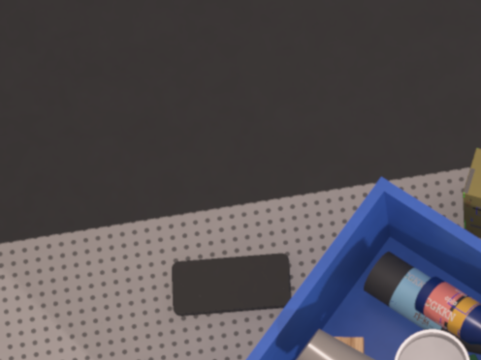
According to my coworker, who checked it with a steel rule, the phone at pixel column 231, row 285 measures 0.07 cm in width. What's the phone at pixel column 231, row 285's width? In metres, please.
Roughly 0.07 meters. The 0.07 cm figure must have the wrong number or unit.

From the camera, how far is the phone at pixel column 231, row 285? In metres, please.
~3 meters

